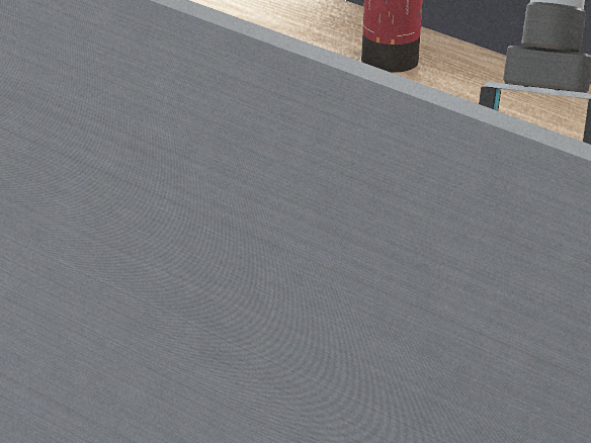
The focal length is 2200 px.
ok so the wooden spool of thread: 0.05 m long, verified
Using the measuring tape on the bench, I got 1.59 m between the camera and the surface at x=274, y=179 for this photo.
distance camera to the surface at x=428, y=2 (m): 3.34
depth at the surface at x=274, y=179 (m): 1.59
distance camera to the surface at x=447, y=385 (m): 1.55
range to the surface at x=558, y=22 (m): 2.25
